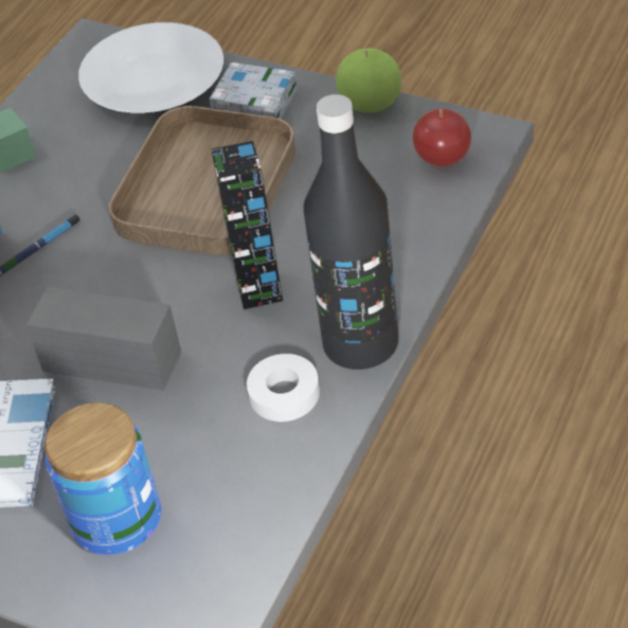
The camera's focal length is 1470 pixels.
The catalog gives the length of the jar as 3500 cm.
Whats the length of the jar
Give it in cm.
It looks closer to 14 cm, so I'd double-check that 3500 cm.

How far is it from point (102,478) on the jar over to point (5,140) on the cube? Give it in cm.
56 cm

